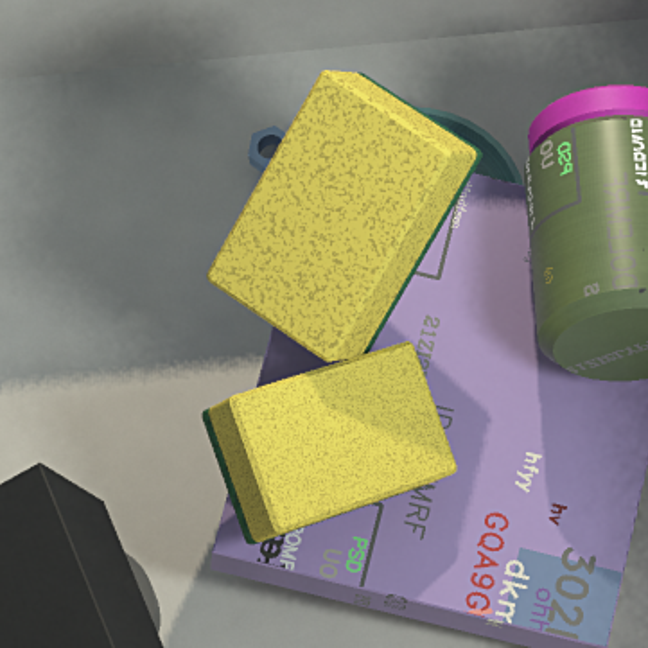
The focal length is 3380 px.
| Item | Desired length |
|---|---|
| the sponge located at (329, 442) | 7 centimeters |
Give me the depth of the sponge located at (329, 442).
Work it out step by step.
Actual span ≈ 9.3 cm
Opposite edges: (224, 476), (433, 405)
Span in pixels = sqrt((433 - 224)^2 + (476 - 405)^2) = 221 px
Distance from the camera = focal length * actual span / span in pixels = 3380 * 9.3 / 221 = 142.2 cm
